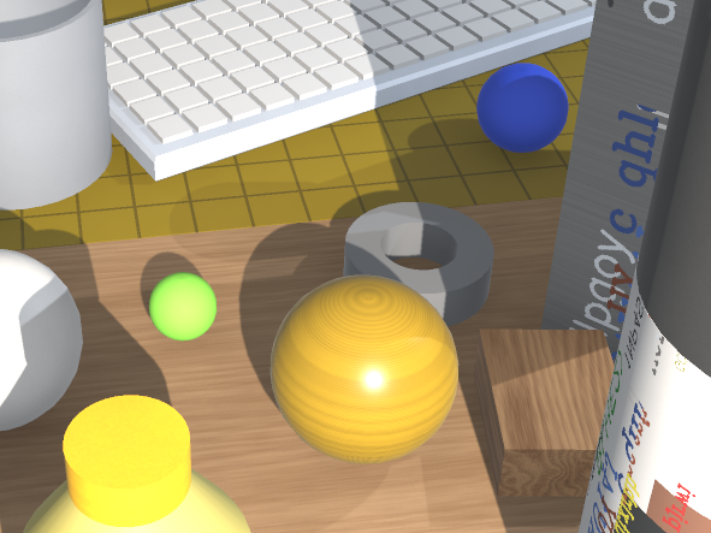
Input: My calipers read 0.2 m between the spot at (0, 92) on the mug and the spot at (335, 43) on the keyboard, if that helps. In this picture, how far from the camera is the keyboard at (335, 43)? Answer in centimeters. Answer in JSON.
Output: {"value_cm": 69}
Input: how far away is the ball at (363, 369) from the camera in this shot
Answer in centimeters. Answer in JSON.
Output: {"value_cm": 44.6}
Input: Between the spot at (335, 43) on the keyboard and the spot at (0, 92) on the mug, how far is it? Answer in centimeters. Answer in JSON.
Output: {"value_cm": 20}
